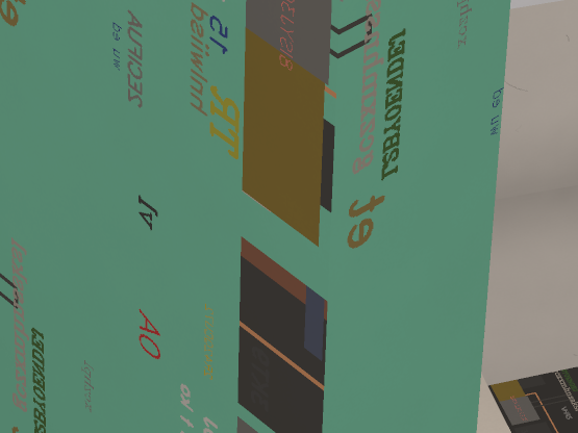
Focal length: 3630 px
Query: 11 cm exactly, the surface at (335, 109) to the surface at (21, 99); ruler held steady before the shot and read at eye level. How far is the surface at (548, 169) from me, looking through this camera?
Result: about 111.7 cm
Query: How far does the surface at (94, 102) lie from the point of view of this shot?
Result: about 73.6 cm
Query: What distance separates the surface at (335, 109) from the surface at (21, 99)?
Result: 11 cm
